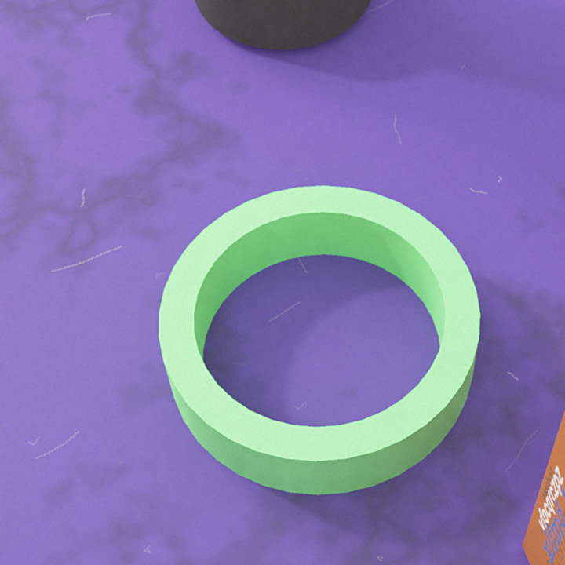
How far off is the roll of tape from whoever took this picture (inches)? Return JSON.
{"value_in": 15}
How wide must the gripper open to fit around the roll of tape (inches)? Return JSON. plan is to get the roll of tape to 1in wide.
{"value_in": 4}
